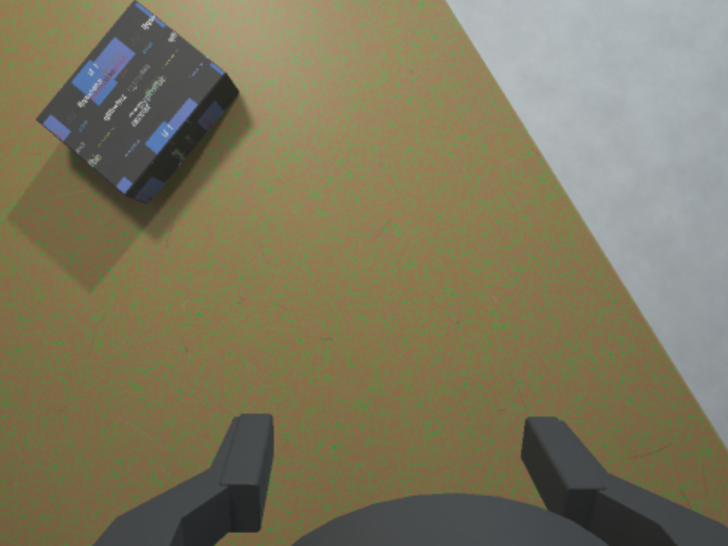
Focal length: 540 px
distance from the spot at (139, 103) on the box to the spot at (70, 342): 0.14 m
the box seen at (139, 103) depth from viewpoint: 0.28 m
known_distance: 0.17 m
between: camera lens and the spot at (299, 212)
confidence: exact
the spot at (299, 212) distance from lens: 0.17 m
